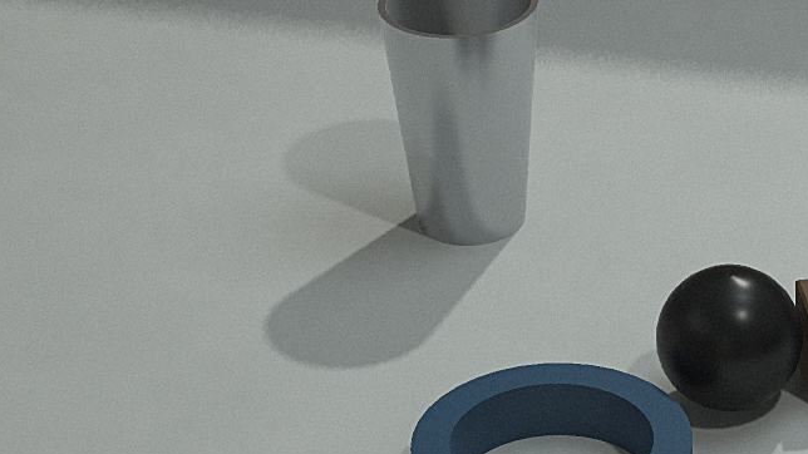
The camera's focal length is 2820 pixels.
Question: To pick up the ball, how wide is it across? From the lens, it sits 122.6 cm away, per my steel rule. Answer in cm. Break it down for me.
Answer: Depth = 122.6 cm (as stated)
Edges: (656, 337), (802, 337)
Size in pixels = 802 - 656 = 146 px
Real size = depth × size in pixels / focal length = 122.6 × 146 / 2820 = 6.3 cm
